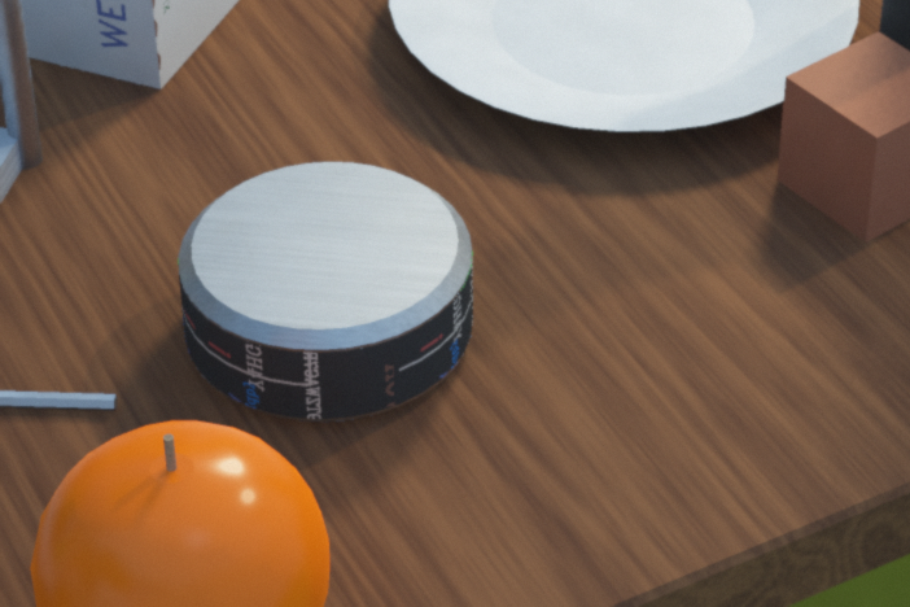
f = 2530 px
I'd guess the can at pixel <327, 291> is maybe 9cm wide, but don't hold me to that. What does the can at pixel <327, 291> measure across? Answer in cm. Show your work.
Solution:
Distance from the camera ≈ 72.6 cm
Opposite edges: (180, 291), (472, 291)
Span in the image = 472 - 180 = 292 px
Actual span = distance from the camera * span in the image / focal length = 72.6 * 292 / 2530 = 8.4 cm
